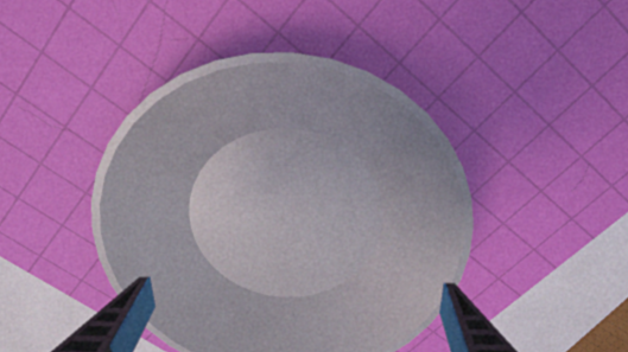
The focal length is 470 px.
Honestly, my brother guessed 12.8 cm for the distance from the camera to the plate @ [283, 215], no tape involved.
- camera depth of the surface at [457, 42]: 16.9 cm.
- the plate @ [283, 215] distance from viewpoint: 19.5 cm.
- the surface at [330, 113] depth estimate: 17 cm.
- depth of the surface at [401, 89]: 17.6 cm.
